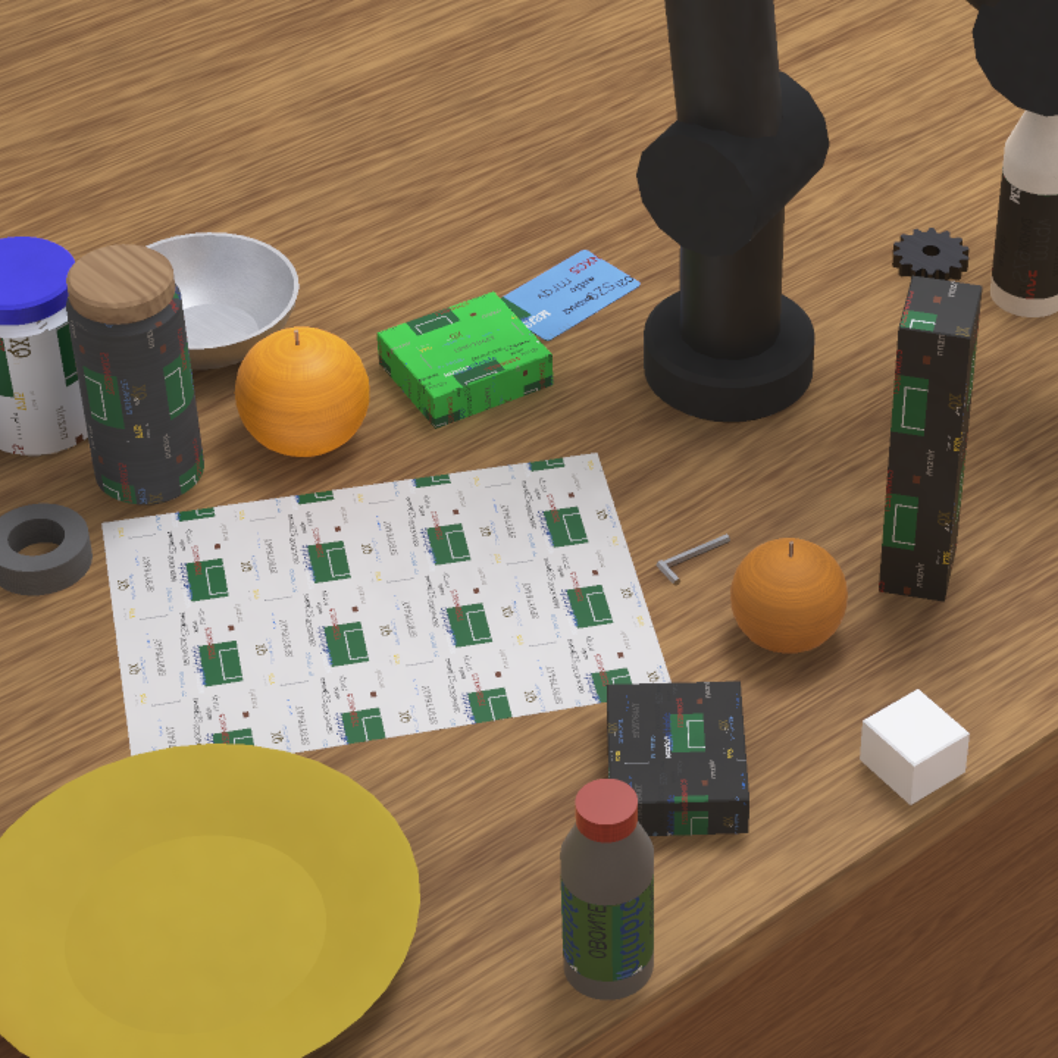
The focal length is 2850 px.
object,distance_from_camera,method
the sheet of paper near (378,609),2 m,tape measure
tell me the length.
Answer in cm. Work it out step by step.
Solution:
Distance from the camera = 200.0 cm (given)
Edges: (117, 649), (635, 576)
Size in the image = √((635 − 117)² + (649 − 576)²) = 523 px
Physical size = distance from the camera × size in the image ÷ focal length = 200.0 × 523 ÷ 2850 = 36.7 cm
